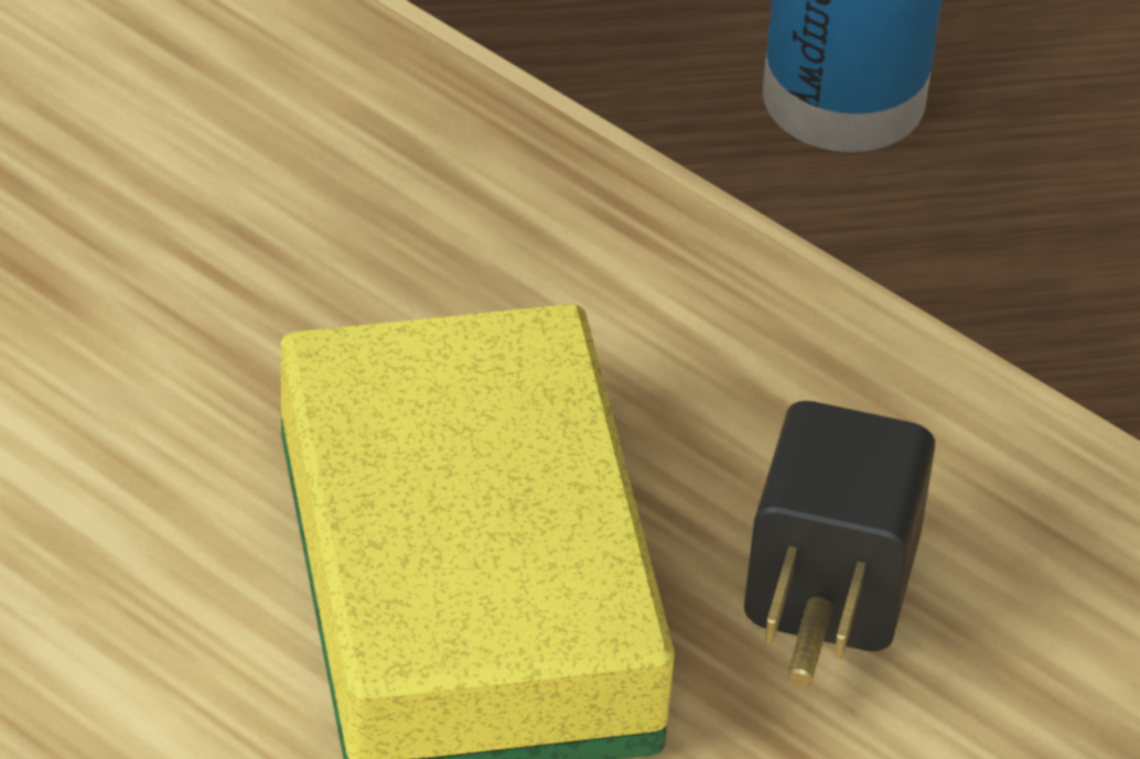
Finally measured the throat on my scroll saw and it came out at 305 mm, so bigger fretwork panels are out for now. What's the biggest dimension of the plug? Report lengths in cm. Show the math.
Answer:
Distance ≈ 80.9 cm
Endpoints: (803, 686), (862, 412)
Size in pixels = √((862 - 803)² + (686 - 412)²) = 280 px
Focal length ≈ 4450 px
Physical size = distance · size in pixels / focal length = 80.9 · 280 / 4450 = 5.1 cm
